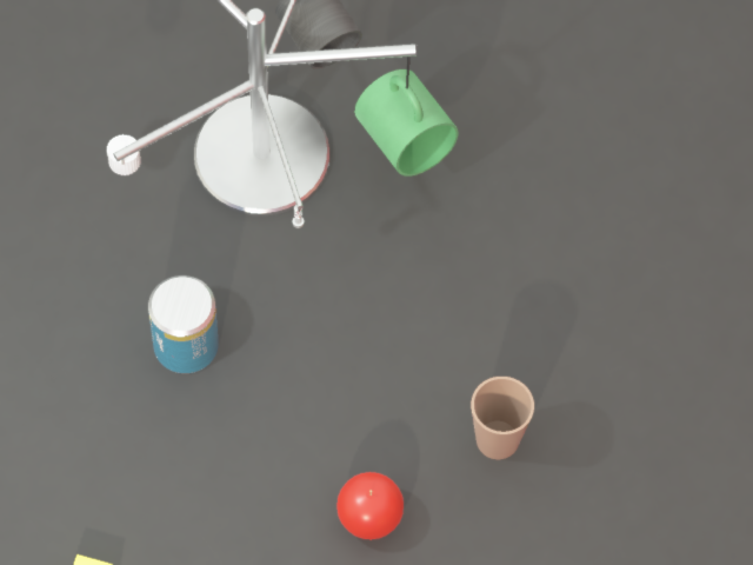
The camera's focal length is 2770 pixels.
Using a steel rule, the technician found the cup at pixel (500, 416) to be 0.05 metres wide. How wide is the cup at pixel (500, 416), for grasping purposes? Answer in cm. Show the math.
True size ≈ 5.0 cm (as stated)
Answer: 5.0 cm
